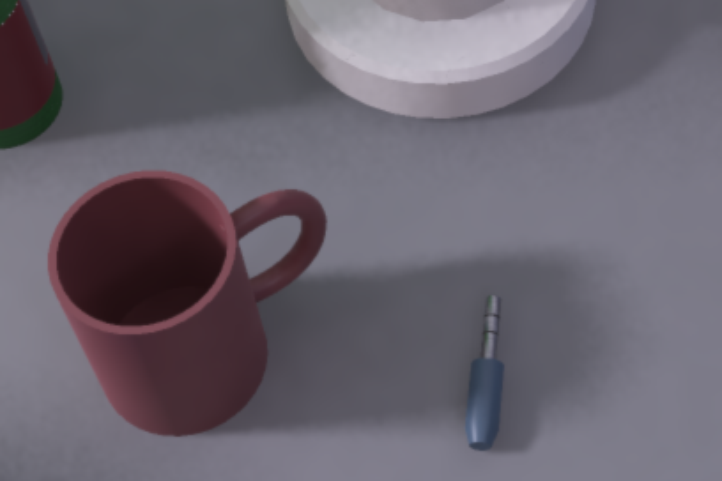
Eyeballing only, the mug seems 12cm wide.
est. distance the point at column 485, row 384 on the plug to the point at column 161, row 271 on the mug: 13.8cm
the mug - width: 9cm
